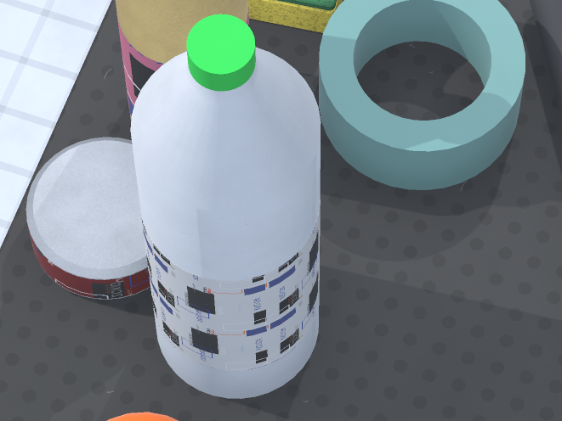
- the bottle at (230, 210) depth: 1.22 m.
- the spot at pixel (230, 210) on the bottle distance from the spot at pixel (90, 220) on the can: 0.23 m.
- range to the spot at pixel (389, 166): 1.46 m.
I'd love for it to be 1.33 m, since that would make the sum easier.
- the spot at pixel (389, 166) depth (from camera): 1.46 m.
